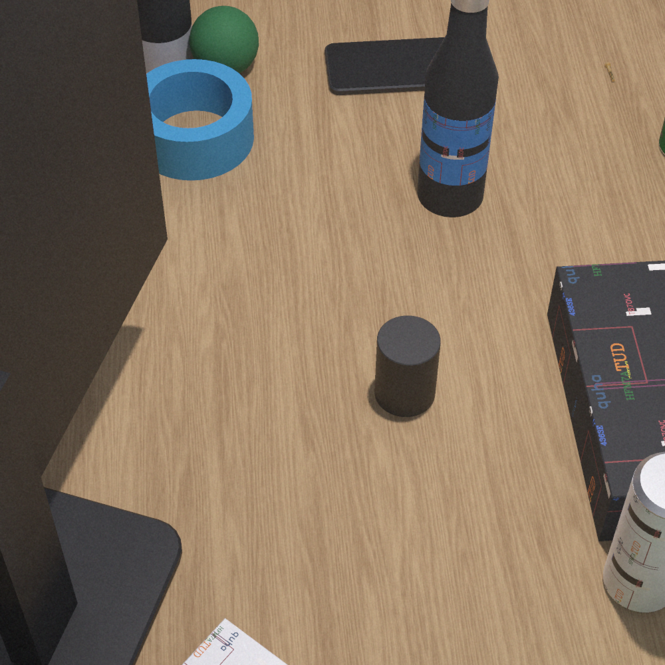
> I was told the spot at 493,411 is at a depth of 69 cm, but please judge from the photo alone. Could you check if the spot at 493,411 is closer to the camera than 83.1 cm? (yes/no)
No
